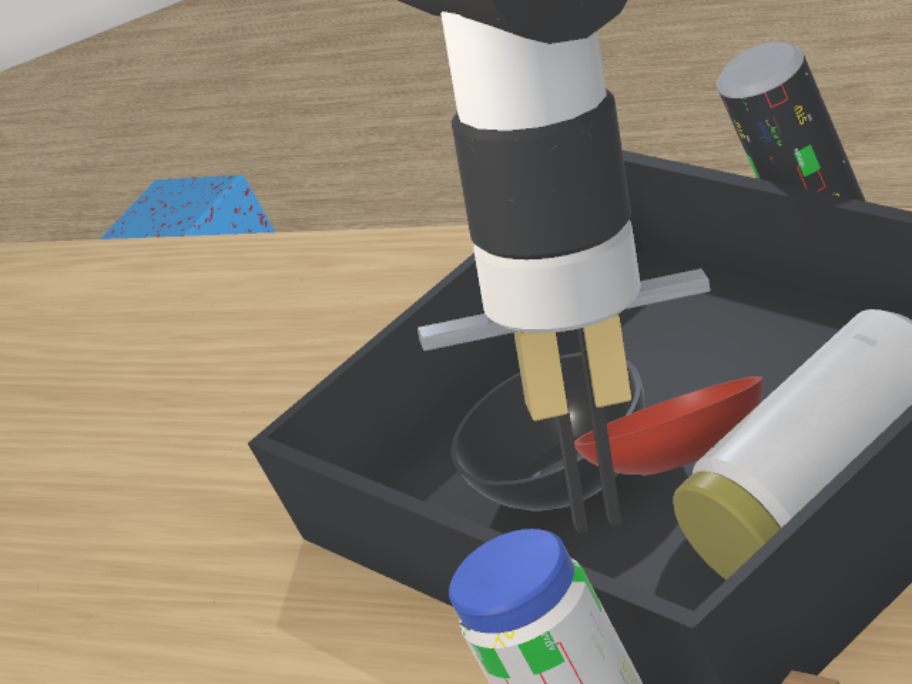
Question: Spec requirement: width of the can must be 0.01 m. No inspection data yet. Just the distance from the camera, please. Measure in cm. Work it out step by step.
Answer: Actual size ≈ 5.2 cm
Edge pixels: (745, 150), (829, 115)
Size in the image = √((829 − 745)² + (150 − 115)²) = 91 px
Focal length ≈ 2800 px
Distance = focal length × actual size / size in the image = 2800 × 5.2 / 91 = 160.0 cm
